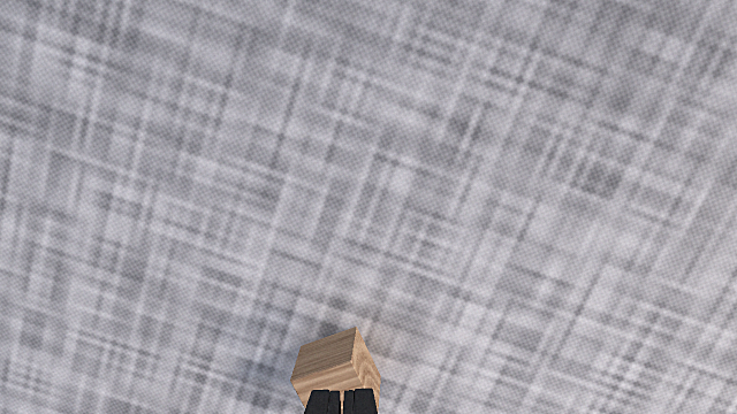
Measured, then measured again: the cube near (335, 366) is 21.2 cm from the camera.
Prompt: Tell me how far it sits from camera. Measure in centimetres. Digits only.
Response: 21.2

